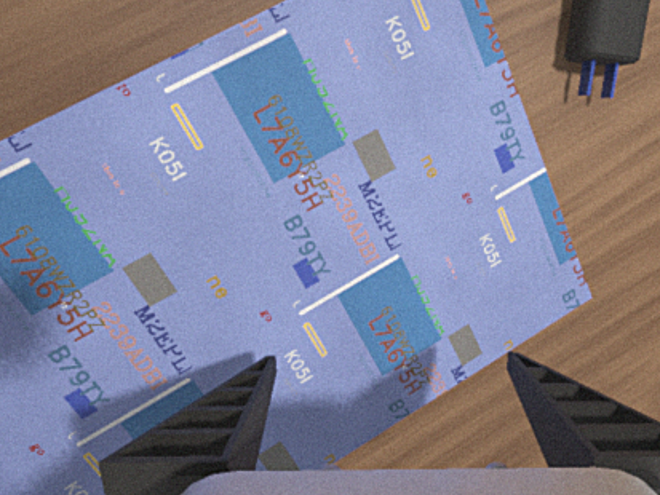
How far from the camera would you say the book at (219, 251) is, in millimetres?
173 millimetres
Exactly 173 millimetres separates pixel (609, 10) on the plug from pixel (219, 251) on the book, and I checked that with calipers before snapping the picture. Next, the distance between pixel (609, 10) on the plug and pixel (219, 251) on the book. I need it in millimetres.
173 millimetres
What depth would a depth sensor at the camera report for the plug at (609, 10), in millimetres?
176 millimetres
